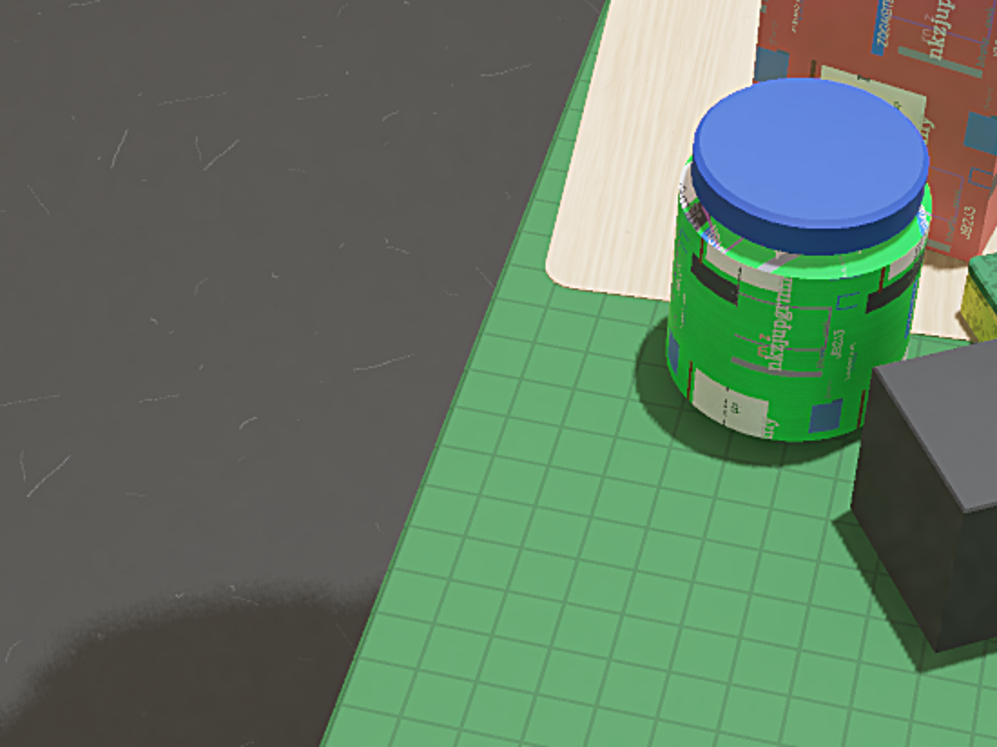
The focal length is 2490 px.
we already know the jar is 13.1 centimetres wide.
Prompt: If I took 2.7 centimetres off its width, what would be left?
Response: It works out to 10.4 centimetres.

